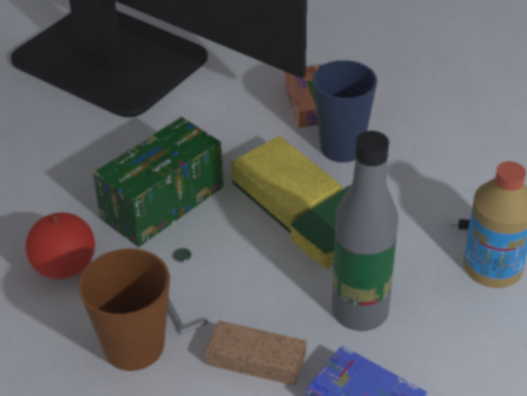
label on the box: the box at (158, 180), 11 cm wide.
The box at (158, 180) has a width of 11 cm.
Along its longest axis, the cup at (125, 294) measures 13.5 cm.
